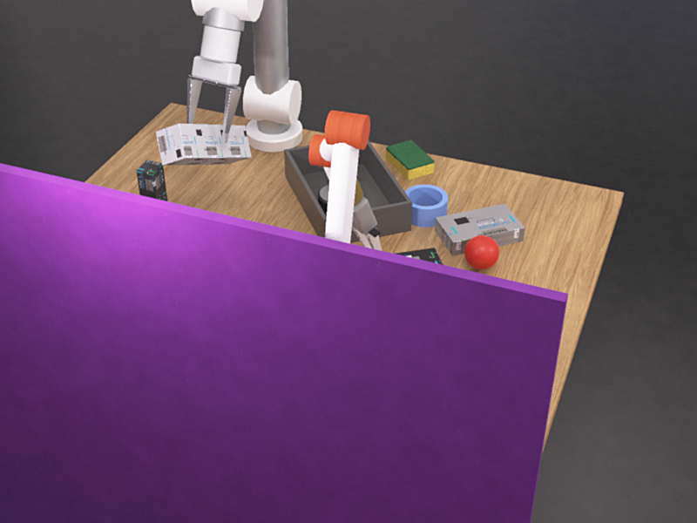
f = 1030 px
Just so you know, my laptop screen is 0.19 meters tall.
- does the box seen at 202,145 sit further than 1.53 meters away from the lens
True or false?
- true
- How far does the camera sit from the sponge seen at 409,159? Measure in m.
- roughly 2.44 meters
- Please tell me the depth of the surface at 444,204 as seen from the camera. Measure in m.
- roughly 2.27 meters
